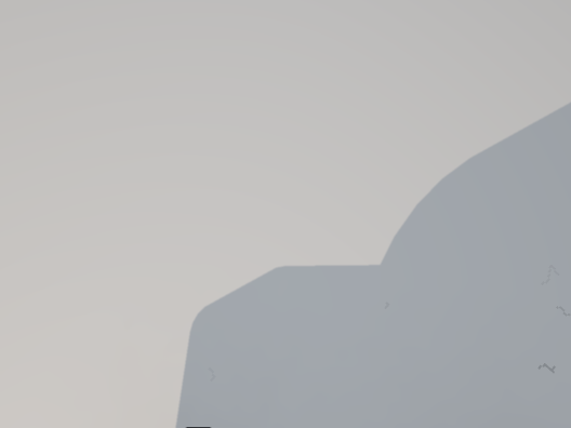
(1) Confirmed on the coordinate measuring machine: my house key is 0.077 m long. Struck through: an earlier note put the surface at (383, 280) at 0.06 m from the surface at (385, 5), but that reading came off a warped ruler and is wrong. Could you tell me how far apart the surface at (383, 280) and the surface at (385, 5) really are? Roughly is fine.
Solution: That's roughly 0.08 m.
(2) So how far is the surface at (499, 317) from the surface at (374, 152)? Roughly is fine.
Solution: Straight line: 0.05 m.
